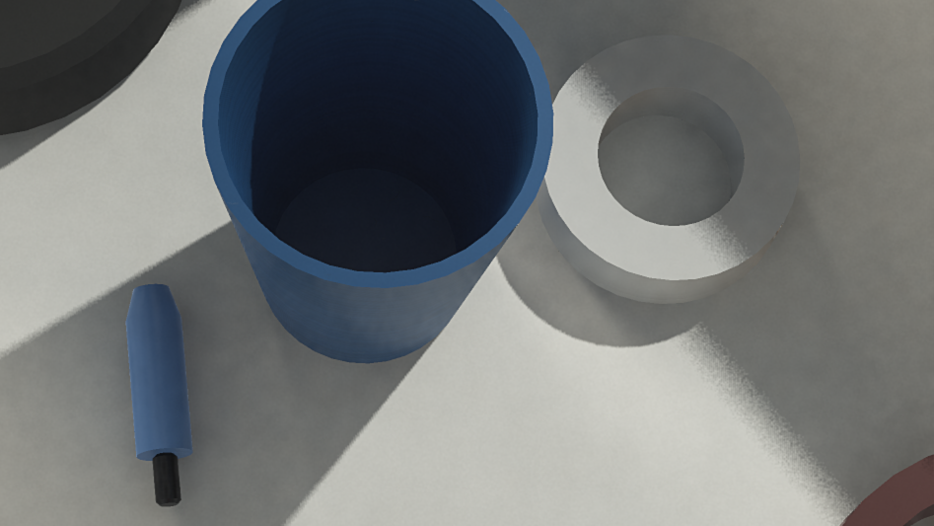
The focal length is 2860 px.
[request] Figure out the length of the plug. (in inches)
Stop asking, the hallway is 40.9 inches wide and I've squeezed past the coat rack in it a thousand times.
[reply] About 1.9 inches.
